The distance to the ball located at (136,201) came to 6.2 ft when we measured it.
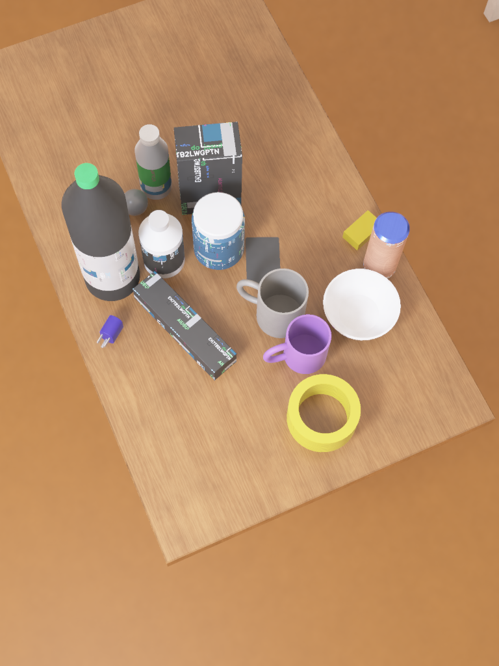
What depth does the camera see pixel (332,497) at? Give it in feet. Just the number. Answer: 8.4
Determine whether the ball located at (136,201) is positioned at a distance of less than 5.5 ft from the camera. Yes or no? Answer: No
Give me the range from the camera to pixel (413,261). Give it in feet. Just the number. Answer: 9.2
